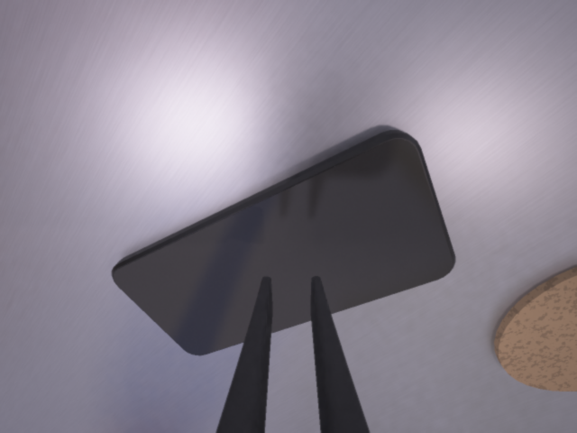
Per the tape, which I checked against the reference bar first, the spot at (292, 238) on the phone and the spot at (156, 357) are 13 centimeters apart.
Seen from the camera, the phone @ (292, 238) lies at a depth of 11.9 centimeters.
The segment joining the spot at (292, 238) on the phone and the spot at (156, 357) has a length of 13 centimeters.
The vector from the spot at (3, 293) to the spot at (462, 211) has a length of 23.9 centimeters.
